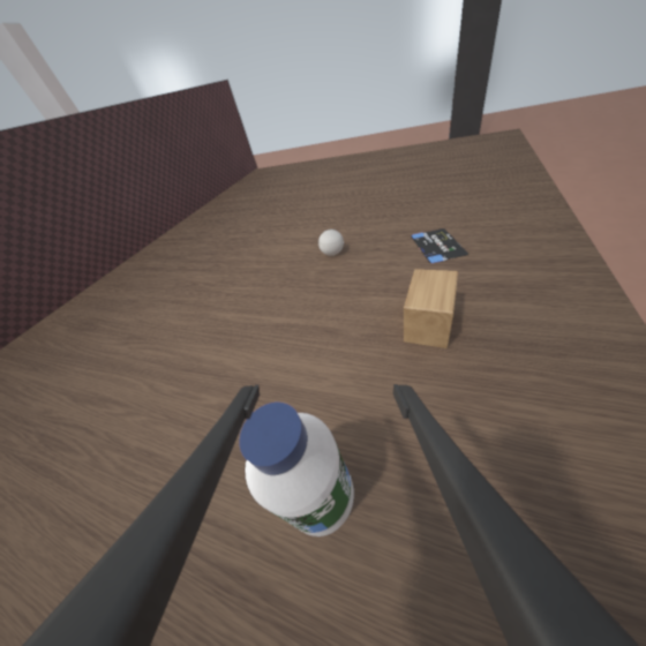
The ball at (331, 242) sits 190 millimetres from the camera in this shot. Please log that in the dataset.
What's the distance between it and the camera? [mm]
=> 190
